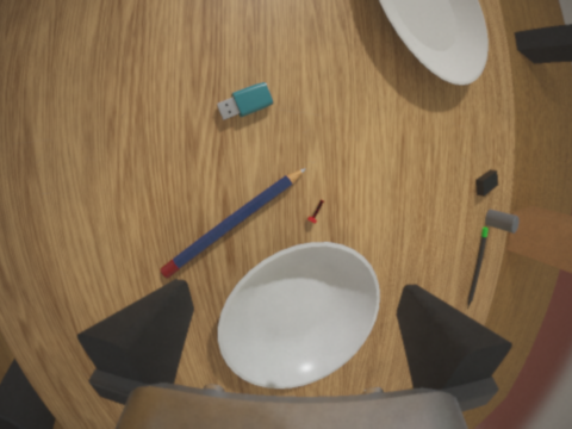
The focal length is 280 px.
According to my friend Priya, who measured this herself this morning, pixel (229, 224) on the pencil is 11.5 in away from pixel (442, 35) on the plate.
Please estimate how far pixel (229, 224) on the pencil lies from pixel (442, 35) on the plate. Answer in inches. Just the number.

11.5

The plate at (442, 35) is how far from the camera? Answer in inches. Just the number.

8.8

